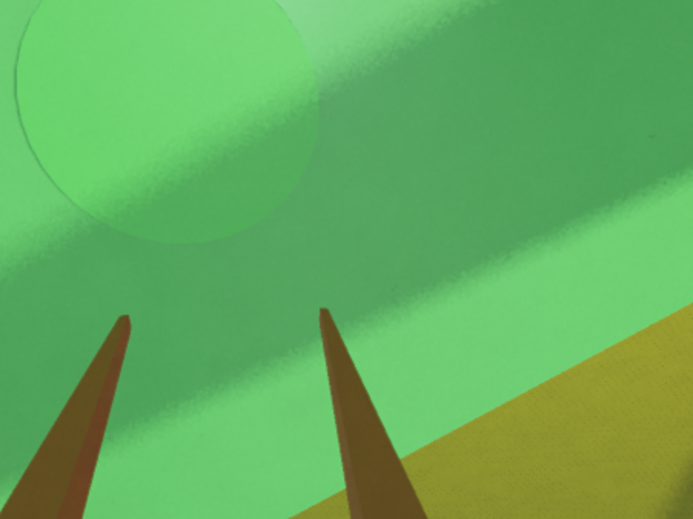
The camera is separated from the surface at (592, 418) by 130.7 centimetres.
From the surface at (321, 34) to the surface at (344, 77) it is 1.4 centimetres.
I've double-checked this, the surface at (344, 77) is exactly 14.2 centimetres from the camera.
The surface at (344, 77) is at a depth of 14.2 centimetres.
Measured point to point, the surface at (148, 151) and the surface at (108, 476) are 17.2 centimetres apart.
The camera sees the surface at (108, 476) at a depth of 22.8 centimetres.
